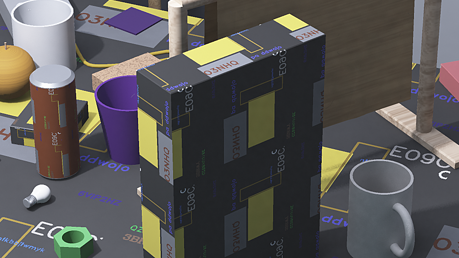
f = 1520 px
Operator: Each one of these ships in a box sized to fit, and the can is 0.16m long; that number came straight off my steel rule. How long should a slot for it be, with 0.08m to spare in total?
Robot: It works out to 0.24m.
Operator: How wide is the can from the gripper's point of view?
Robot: In reality, the can is 0.06m wide.
